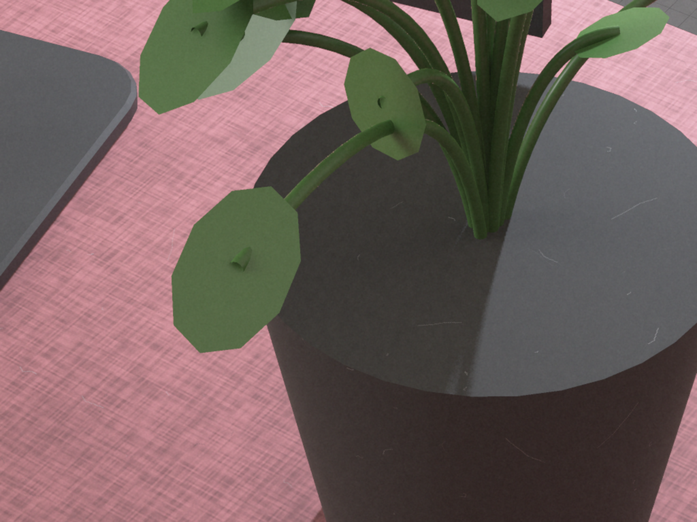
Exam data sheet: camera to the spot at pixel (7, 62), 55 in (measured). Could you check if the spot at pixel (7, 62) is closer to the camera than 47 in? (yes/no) No
